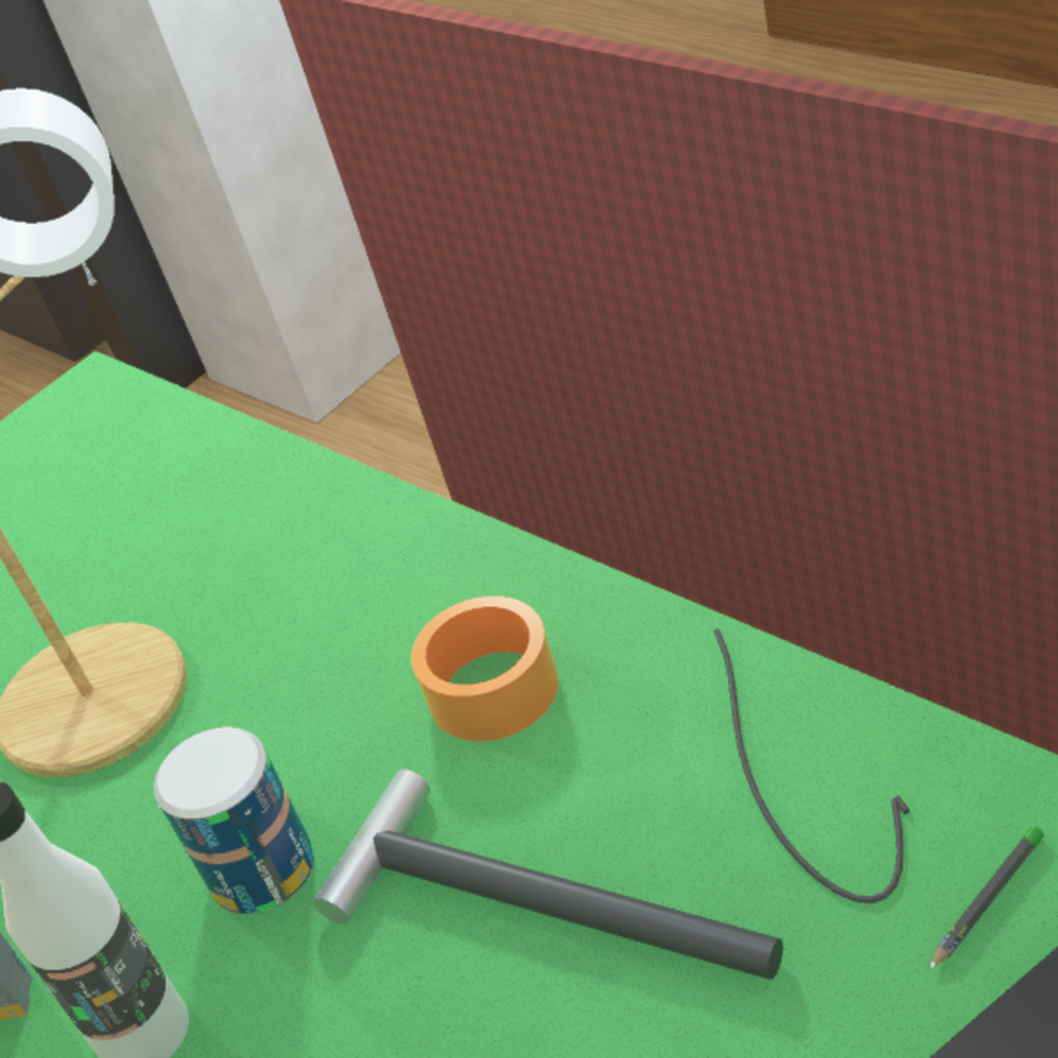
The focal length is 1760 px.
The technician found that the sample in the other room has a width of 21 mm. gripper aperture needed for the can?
71 mm

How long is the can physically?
125 mm

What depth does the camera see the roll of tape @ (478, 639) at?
1287 mm

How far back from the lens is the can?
1101 mm

